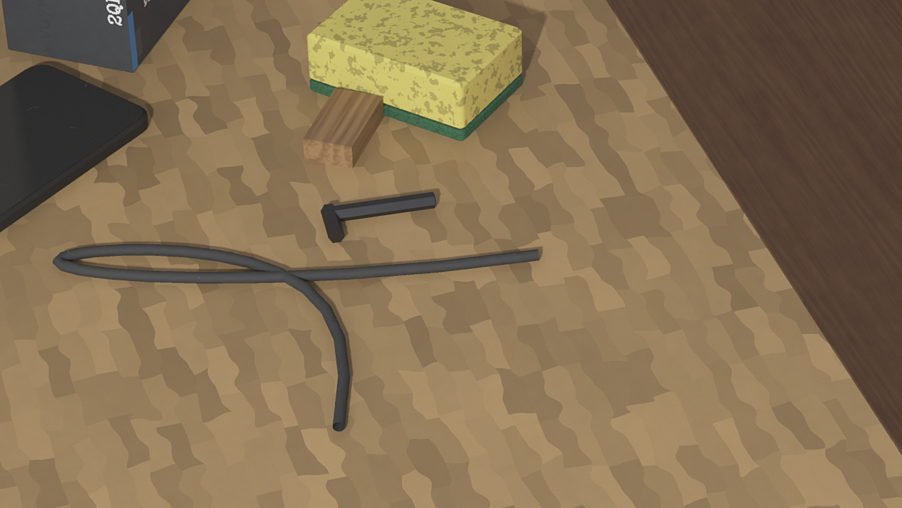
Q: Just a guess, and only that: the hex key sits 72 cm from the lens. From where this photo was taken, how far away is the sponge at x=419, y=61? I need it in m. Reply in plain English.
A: The distance from the camera to the sponge at x=419, y=61 is 1.37 metres.
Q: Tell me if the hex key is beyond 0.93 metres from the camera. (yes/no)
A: yes
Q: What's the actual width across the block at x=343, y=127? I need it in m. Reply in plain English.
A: The physical width of the block at x=343, y=127 comes out to 0.03 metres.
